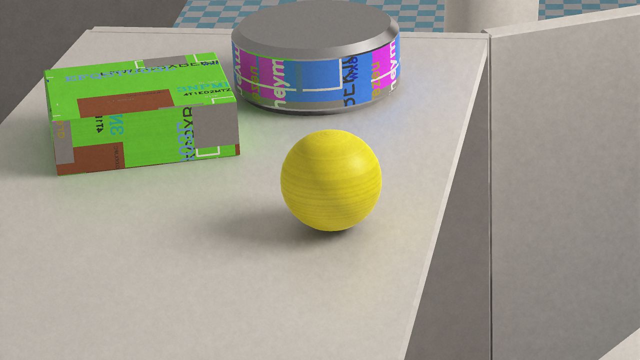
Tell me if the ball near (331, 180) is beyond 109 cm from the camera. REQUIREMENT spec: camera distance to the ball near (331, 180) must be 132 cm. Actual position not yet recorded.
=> No.
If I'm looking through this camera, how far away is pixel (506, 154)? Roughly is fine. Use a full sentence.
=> The z-distance from the camera to pixel (506, 154) is 100 cm.
